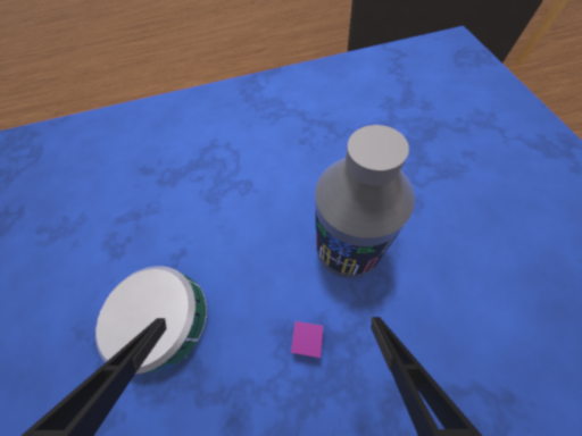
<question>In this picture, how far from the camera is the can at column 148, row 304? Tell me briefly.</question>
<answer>Around 21.3 centimeters.</answer>
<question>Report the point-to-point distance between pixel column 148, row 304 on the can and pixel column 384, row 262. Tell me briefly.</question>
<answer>approx 21.6 centimeters</answer>
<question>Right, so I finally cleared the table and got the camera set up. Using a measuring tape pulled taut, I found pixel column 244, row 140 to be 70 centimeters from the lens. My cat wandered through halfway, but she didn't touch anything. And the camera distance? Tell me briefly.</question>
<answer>Depth: 70 centimeters.</answer>
